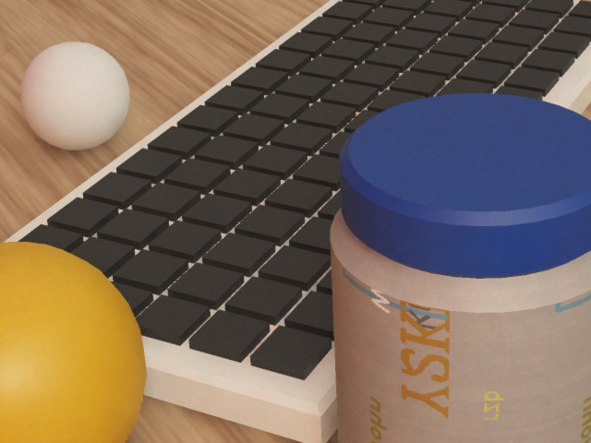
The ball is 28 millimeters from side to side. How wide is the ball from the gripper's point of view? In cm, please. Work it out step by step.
Real size ≈ 2.8 cm (given)
So the width is 2.8 cm.
